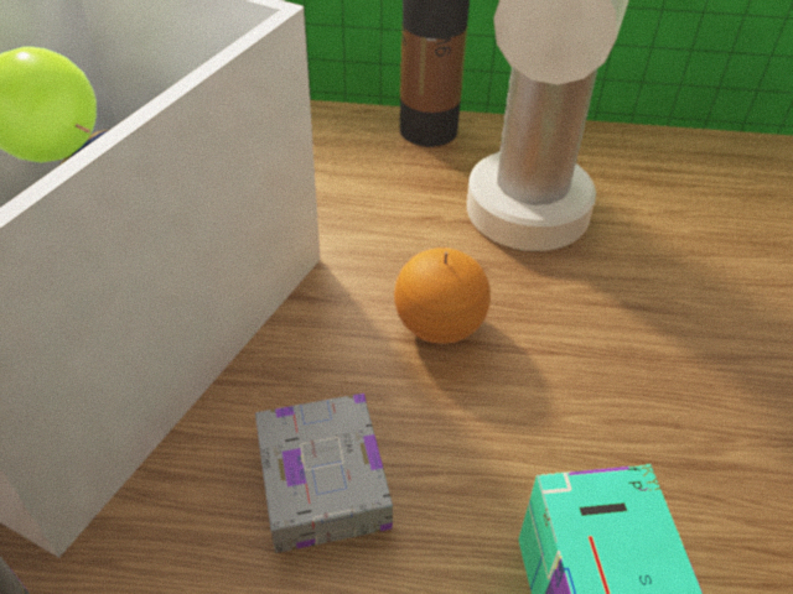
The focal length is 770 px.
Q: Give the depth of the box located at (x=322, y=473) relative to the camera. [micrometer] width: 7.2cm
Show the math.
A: Actual size = 7.2 cm, as given
Edge pixels: (265, 483), (380, 459)
Size in pixels = √((380 − 265)² + (483 − 459)²) = 117 px
Distance = focal length × actual size ÷ size in pixels = 770 × 7.2 ÷ 117 = 47.4 cm
